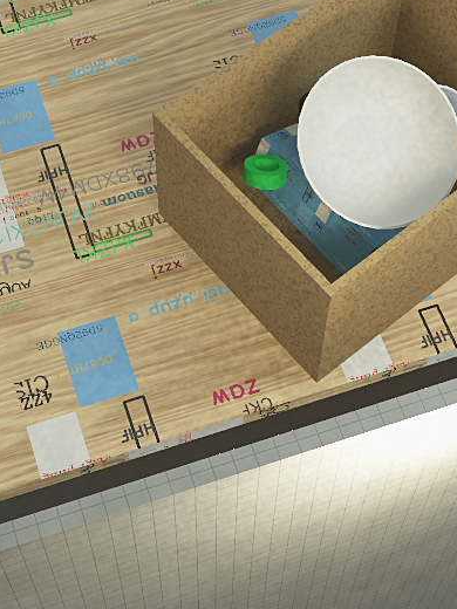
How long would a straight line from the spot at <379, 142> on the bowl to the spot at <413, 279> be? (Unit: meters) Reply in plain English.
roughly 0.16 meters
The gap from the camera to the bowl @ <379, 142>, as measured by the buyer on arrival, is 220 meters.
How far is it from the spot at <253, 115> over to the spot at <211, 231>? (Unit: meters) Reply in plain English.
About 0.17 meters.
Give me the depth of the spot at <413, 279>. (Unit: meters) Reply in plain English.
It's roughly 1.58 meters from the lens.
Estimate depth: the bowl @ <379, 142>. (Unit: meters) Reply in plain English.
It looks closer to 1.59 meters, so I'd double-check that 220 meters.
